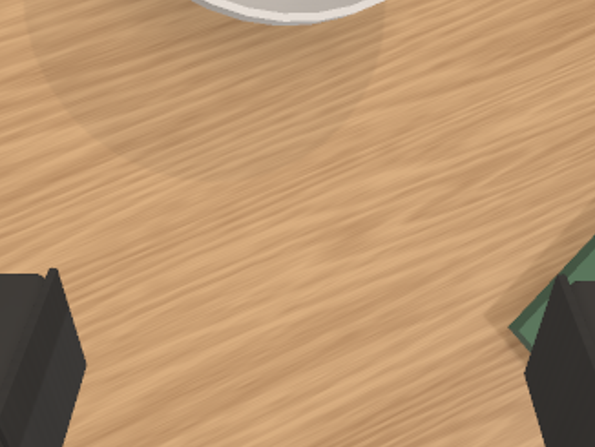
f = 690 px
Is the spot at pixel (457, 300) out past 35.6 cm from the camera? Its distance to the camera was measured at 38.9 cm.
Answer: yes
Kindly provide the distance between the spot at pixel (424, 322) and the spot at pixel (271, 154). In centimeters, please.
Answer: roughly 12.4 cm
